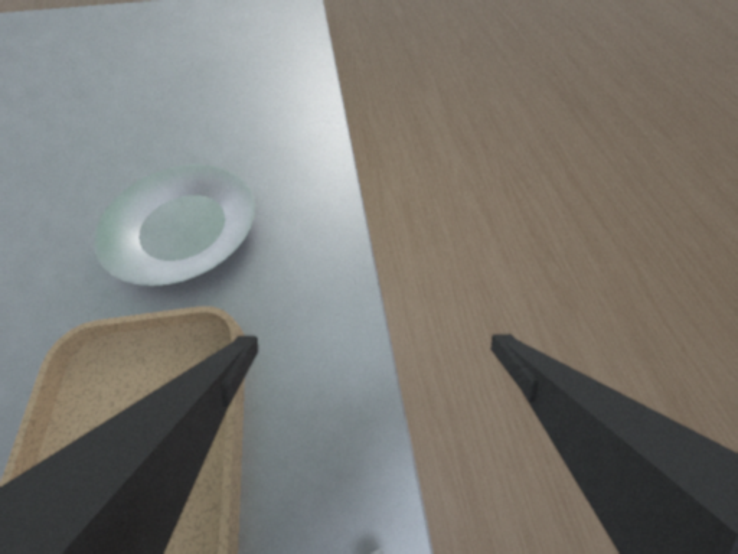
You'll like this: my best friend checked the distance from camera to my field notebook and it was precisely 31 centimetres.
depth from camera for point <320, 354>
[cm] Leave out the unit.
27.6
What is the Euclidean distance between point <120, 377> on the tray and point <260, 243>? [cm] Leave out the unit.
15.5
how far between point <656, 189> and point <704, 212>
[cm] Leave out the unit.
16.5
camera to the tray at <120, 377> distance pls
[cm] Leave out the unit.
26.5
